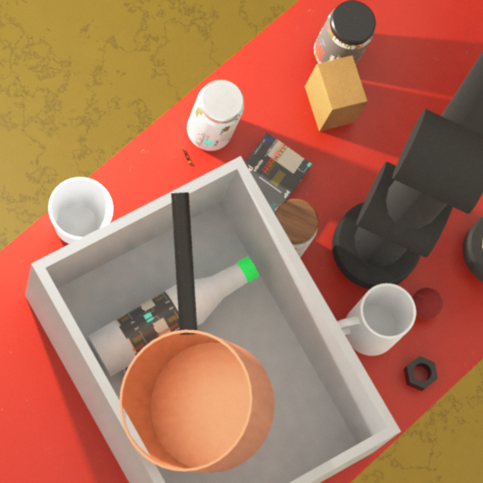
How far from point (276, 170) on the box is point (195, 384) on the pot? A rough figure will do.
around 0.3m
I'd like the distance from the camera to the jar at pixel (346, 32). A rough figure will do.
around 2.7m
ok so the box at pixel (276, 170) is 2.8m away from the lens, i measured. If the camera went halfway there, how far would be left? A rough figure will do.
1.4m
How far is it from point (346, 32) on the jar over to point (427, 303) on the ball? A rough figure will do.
around 0.4m
